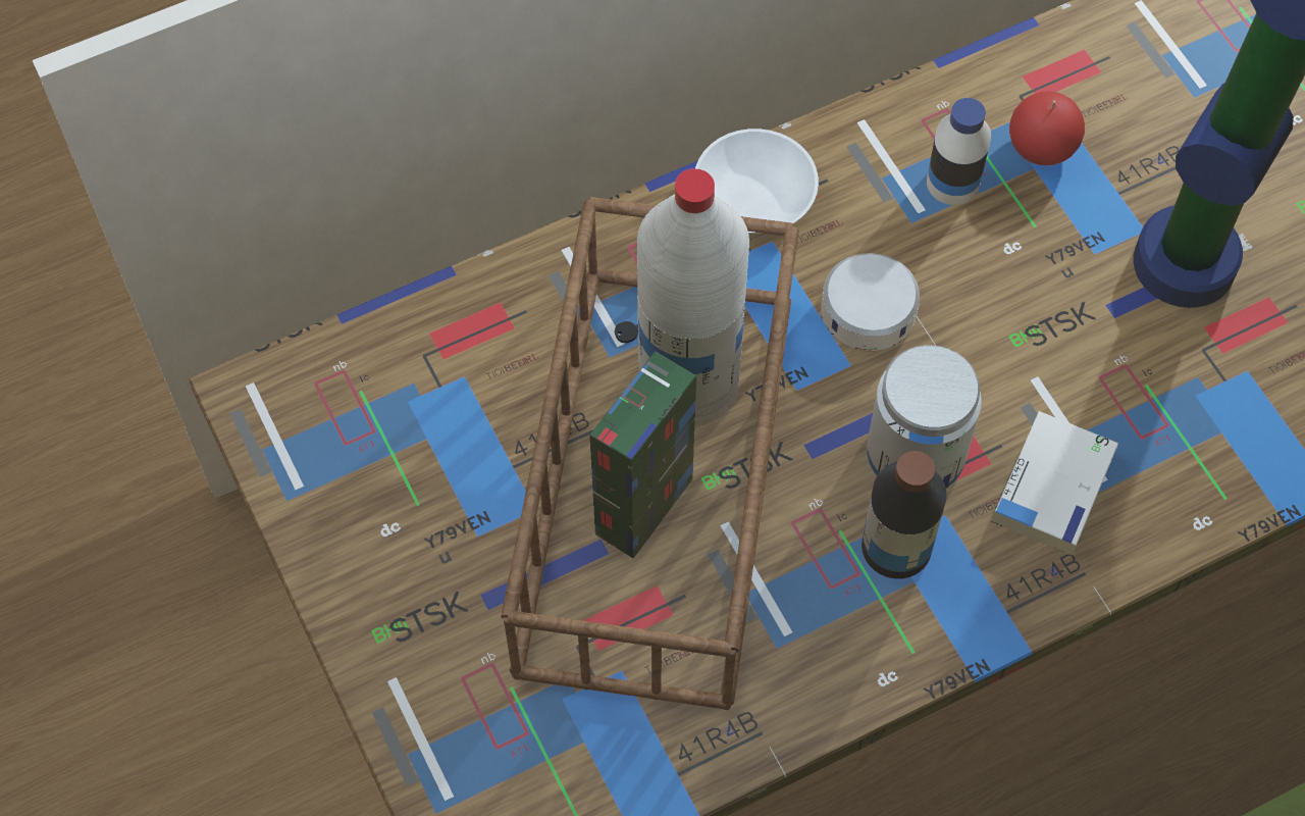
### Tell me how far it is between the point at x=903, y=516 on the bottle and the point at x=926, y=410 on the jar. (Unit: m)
About 0.09 meters.

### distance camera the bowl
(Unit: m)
About 2.01 meters.

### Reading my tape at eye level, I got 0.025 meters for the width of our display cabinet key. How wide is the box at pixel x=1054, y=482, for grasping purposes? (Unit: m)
About 0.07 meters.

